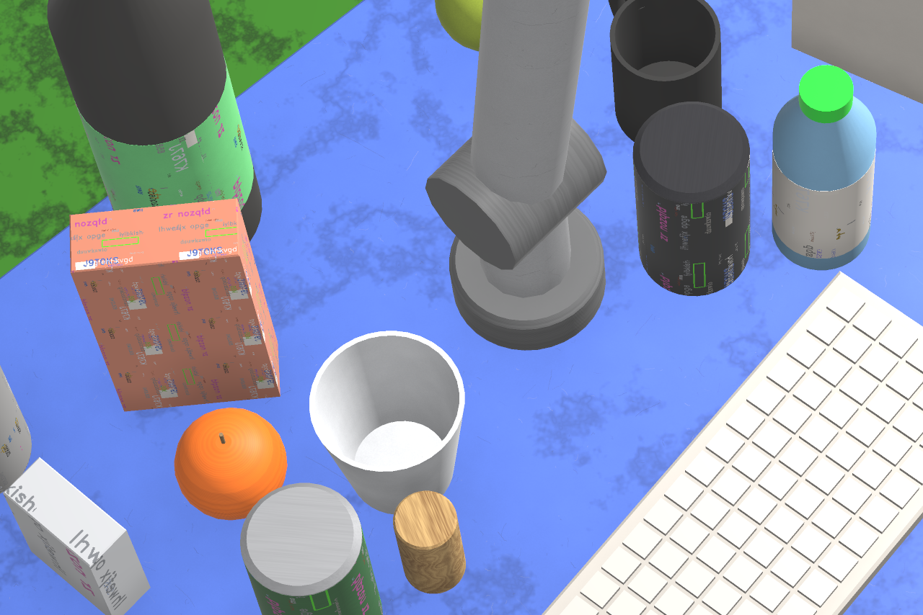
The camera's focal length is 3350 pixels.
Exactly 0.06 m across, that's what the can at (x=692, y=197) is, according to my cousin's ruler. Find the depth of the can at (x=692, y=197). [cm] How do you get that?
Actual span ≈ 6.0 cm, as given
Edges: (635, 198), (749, 198)
Span in the image = 749 − 635 = 114 px
Distance from the camera = focal length × actual span / span in the image = 3350 × 6.0 / 114 = 176.3 cm
